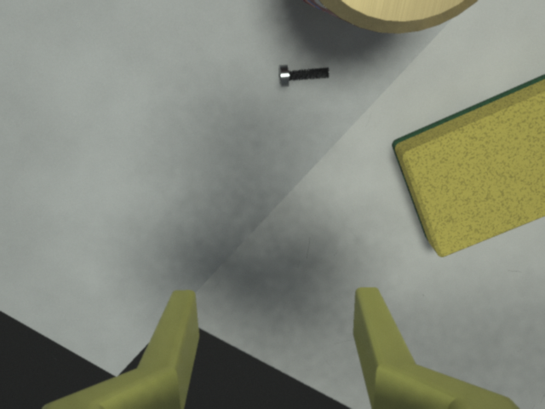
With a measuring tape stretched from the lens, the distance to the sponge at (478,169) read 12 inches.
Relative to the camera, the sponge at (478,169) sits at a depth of 12 inches.
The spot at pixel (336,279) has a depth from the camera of 14.3 inches.
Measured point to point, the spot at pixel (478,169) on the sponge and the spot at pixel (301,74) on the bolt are 4.7 inches apart.
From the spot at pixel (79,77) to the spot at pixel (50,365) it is 64 inches.
